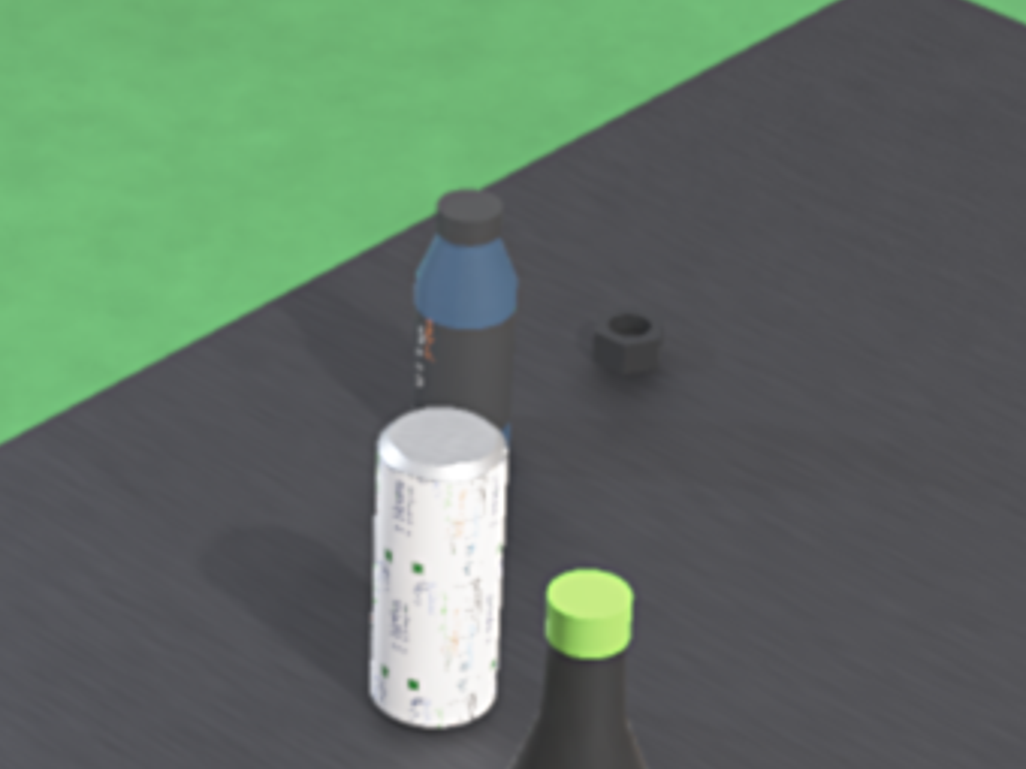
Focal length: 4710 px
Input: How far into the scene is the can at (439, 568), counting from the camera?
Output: 1.96 m
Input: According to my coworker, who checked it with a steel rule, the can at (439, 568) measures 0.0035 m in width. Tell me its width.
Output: It looks closer to 0.05 m, so I'd double-check that 0.0035 m.
